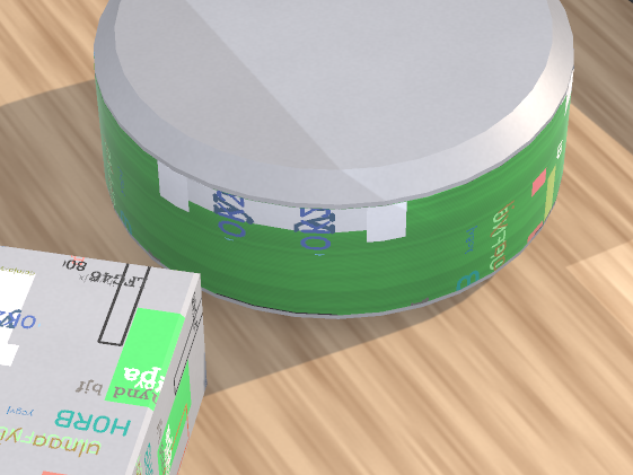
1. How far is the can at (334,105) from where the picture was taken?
It's 36.2 cm away.
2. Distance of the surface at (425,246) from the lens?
Depth: 36 cm.
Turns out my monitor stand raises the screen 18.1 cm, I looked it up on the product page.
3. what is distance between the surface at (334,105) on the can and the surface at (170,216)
My estimate is 3.4 cm.
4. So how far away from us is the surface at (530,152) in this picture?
The depth is 36.3 cm.
